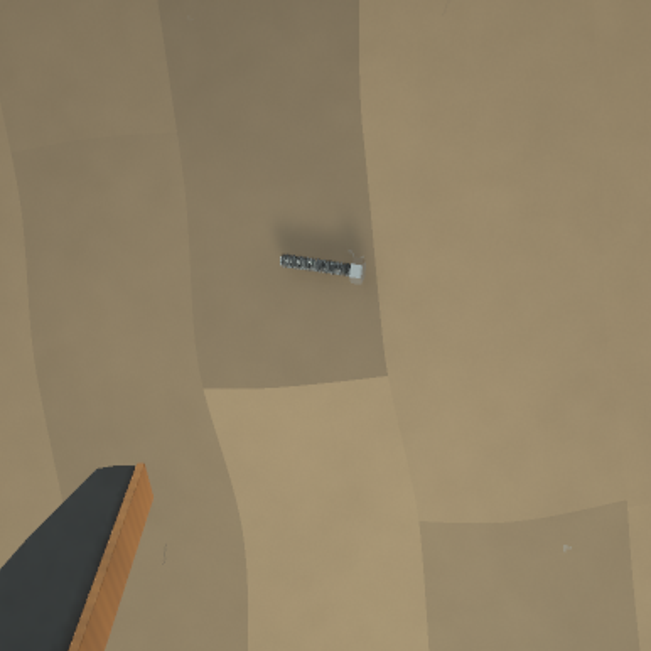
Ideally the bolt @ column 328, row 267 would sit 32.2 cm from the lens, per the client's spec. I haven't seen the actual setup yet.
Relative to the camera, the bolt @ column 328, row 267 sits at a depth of 18.2 cm.
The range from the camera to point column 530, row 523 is 17.8 cm.
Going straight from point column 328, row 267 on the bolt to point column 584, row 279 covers 6.9 cm.
